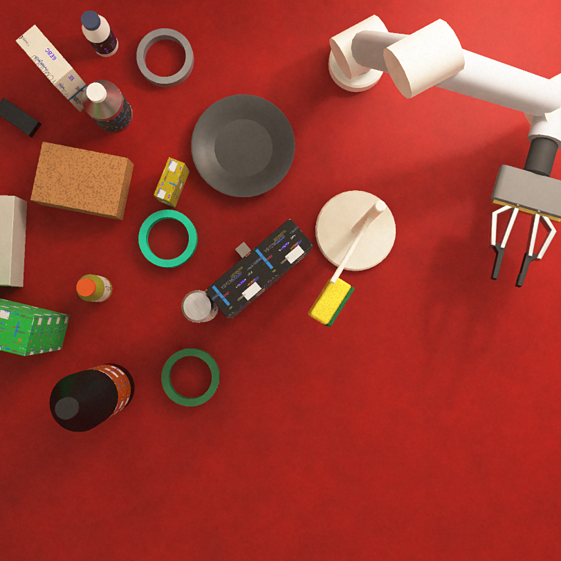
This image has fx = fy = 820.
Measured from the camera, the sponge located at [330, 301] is 1.18 m away.
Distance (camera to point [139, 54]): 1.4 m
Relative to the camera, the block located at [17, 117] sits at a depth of 1.4 m.
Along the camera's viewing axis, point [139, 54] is 1.4 m out.
